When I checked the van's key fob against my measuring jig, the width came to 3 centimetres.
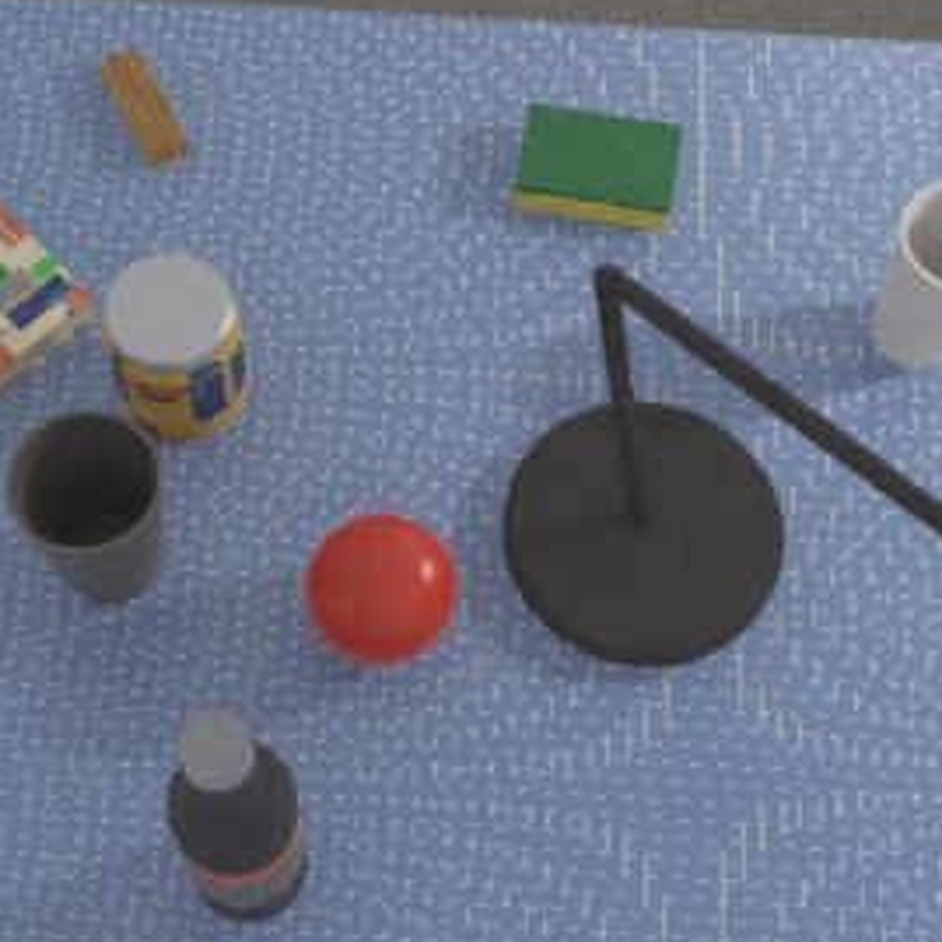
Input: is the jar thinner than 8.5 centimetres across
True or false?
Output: True
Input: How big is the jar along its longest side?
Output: 10.4 centimetres
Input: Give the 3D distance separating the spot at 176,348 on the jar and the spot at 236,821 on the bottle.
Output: 28.3 centimetres
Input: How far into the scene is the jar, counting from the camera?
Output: 100.8 centimetres
